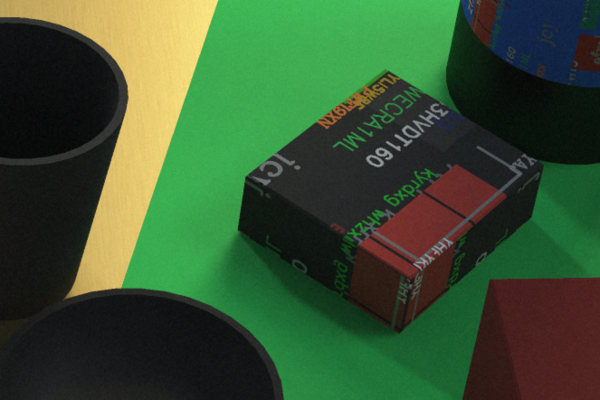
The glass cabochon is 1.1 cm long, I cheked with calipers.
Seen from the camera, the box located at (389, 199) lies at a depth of 105.6 cm.
